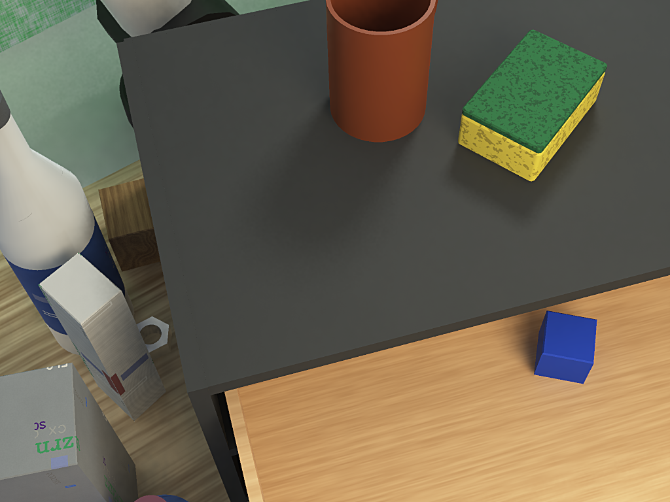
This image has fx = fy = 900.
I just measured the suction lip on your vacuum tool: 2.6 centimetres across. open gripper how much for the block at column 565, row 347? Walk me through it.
Distance ≈ 63.7 cm
Endpoints: (538, 342), (594, 352)
Size in pixels = √((594 − 538)² + (352 − 342)²) = 57 px
True size = distance × size in pixels ÷ focal length = 63.7 × 57 ÷ 900 = 4.0 cm
